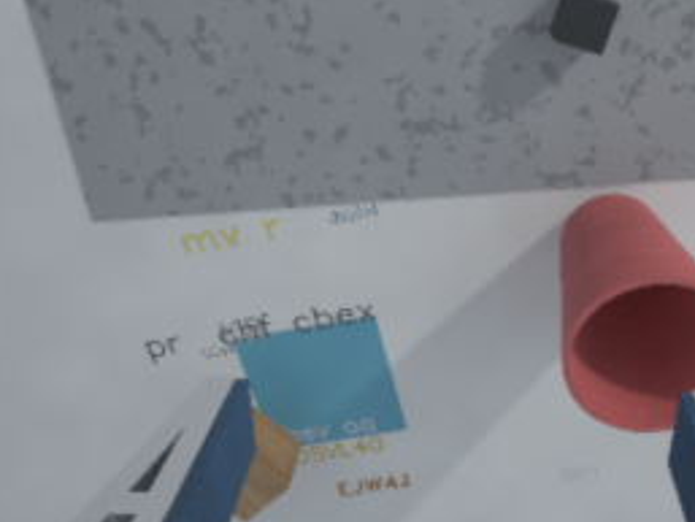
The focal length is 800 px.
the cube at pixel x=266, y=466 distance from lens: 0.451 m
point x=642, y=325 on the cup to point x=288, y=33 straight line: 0.217 m
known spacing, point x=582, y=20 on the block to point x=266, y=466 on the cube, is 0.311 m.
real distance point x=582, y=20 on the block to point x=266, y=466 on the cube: 0.311 m
